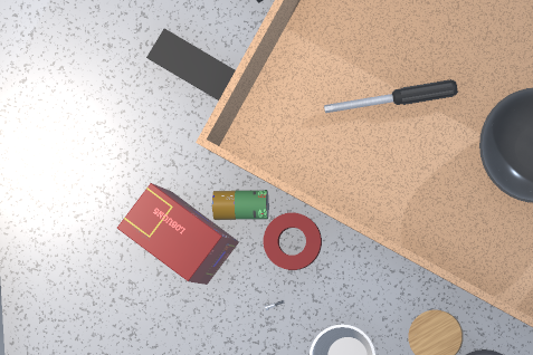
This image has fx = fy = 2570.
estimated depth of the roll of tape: 2.91 m
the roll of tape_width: 0.06 m
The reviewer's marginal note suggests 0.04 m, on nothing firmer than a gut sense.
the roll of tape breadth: 0.06 m
